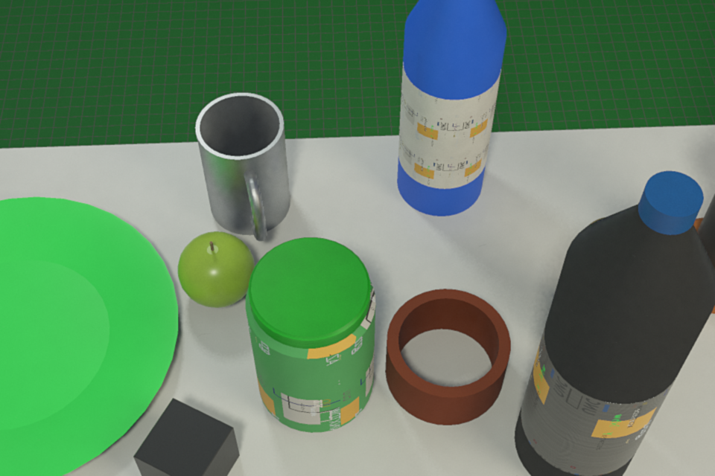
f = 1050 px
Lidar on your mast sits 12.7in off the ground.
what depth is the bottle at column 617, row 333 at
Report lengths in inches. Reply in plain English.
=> Close to 23in.
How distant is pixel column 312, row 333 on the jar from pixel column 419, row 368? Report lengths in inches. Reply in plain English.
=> About 6.7in.
